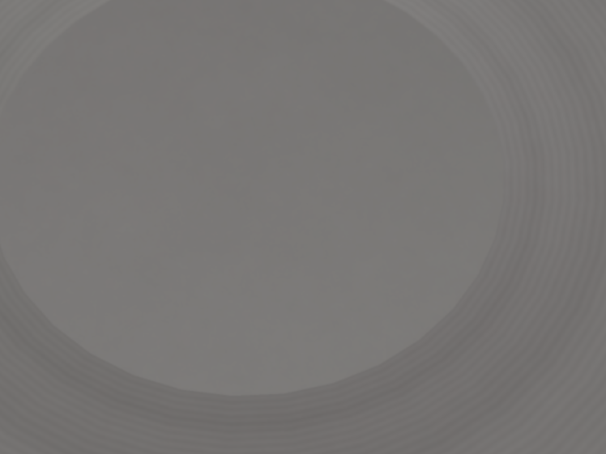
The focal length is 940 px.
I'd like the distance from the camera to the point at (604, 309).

8.2 inches from the camera.

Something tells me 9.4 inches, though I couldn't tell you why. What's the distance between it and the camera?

Around 8.2 inches.

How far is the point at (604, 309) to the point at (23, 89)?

Roughly 6 inches.

